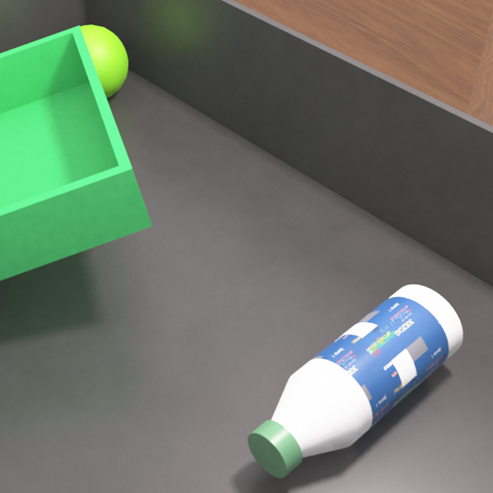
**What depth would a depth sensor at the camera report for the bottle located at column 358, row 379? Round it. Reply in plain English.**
It's roughly 51 cm from the lens.

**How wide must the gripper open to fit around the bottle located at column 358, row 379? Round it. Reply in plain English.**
I'd estimate 5 cm.

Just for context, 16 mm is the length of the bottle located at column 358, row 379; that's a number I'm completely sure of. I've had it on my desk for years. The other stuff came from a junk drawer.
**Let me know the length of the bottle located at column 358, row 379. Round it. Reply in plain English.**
About 16 cm, going by the photo. Is 16 mm a typo?

